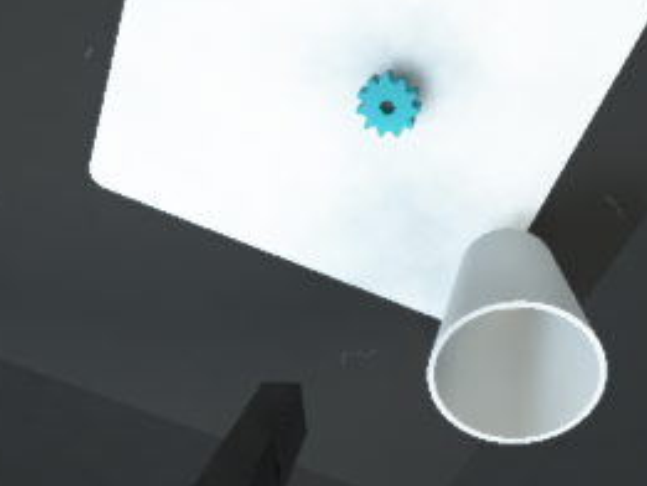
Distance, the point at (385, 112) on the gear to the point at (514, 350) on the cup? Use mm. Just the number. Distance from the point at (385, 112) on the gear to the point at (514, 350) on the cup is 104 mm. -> 104
